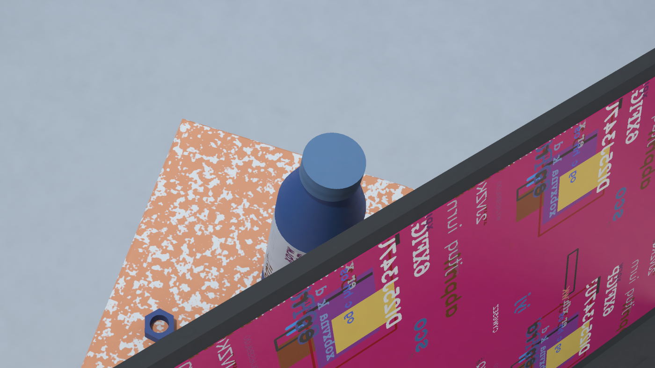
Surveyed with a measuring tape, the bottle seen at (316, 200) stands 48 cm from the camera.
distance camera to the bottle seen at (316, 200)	48 cm
